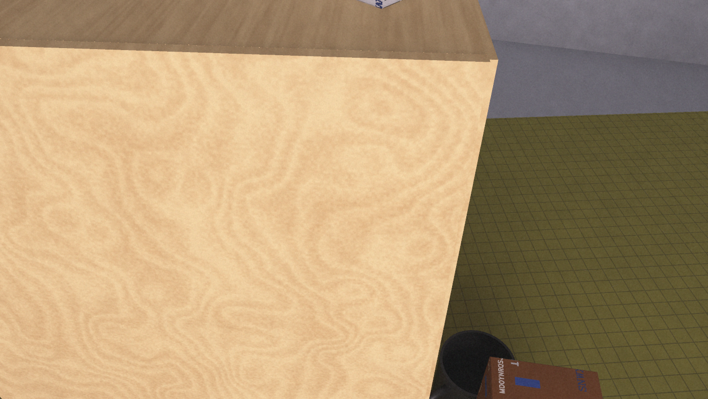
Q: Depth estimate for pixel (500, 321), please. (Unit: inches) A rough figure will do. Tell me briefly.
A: 29 inches.
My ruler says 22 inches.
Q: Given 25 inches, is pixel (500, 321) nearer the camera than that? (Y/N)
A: Y.
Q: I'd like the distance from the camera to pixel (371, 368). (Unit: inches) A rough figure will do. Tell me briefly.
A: 10 inches from the camera.
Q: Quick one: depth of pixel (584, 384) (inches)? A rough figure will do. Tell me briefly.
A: Depth: 14 inches.
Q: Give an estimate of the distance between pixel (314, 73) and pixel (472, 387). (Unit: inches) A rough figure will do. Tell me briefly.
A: 17 inches
